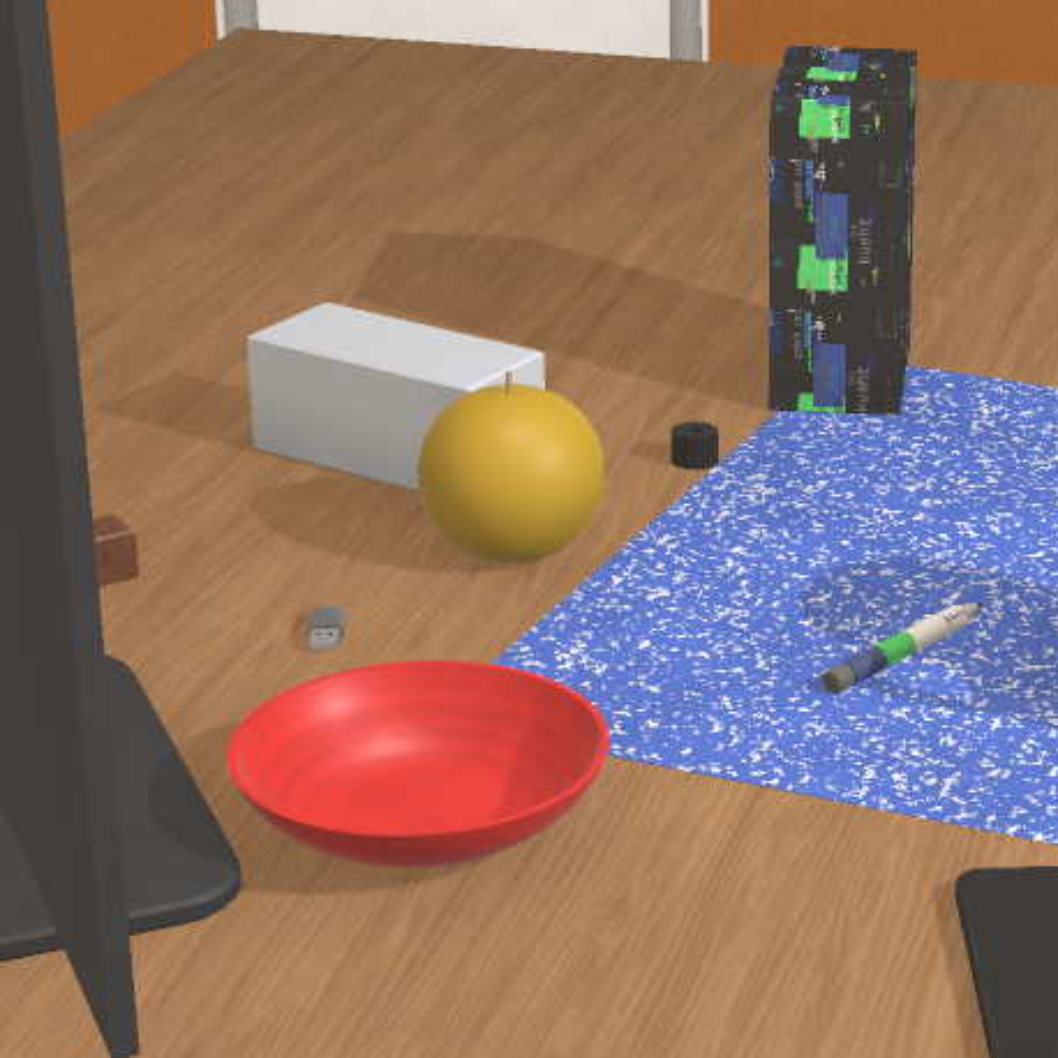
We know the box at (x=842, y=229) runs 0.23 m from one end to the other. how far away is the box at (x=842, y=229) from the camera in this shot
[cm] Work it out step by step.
Real span = 23.0 cm (from the question)
Endpoints: (835, 411), (844, 48)
Span in pixels = √((844 - 835)² + (411 - 48)²) = 363 px
Focal length ≈ 3130 px
Distance = focal length × real span / span in pixels = 3130 × 23.0 / 363 = 198.3 cm
